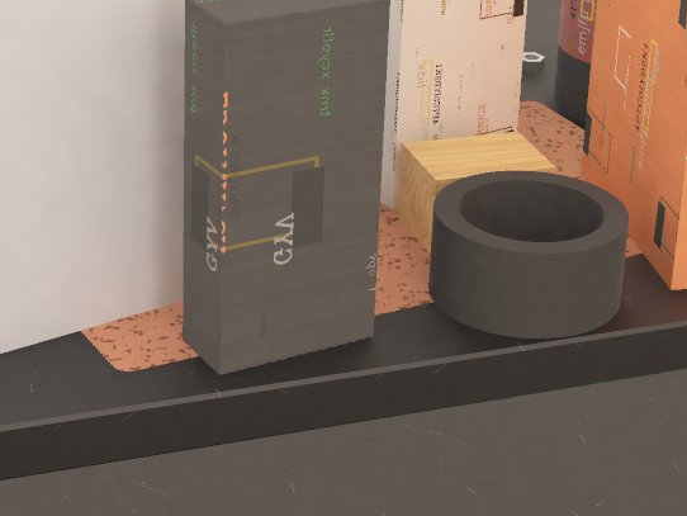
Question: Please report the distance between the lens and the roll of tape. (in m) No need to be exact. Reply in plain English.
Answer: The roll of tape sits 1.04 metres from the camera.

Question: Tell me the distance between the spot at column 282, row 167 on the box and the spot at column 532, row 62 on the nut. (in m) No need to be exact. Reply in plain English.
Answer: A string stretched from the spot at column 282, row 167 on the box to the spot at column 532, row 62 on the nut would measure 0.45 metres.

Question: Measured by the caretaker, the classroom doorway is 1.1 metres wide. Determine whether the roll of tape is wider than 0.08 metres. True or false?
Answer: true

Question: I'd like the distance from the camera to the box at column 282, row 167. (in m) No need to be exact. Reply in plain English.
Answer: The depth of the box at column 282, row 167 is 0.98 metres.

